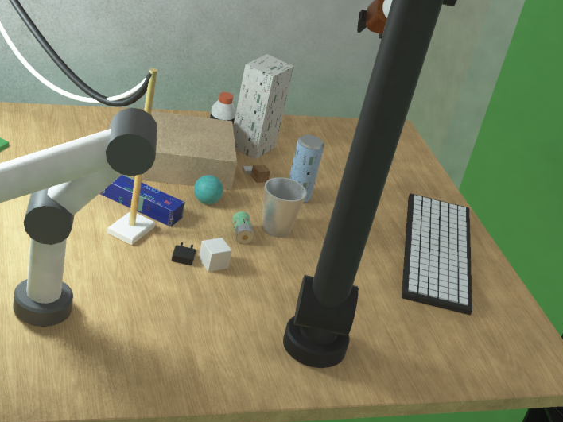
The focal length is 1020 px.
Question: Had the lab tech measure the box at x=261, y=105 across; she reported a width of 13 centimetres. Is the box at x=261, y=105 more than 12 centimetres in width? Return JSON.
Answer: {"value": true}

